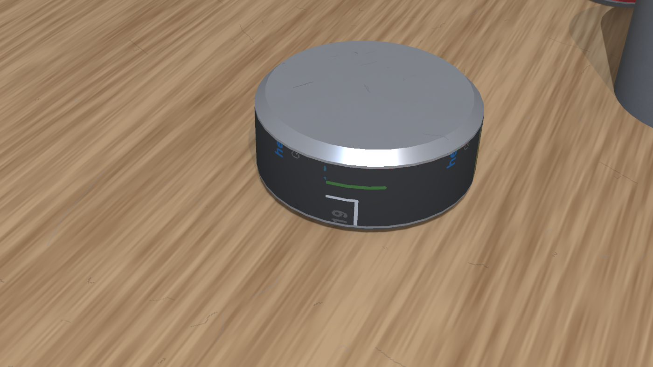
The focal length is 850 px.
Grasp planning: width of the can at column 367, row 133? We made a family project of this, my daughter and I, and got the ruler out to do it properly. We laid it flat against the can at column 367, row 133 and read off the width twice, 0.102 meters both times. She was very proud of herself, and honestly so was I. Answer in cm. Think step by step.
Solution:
Real span = 10.2 cm (your figure)
So the width is 10.2 cm.
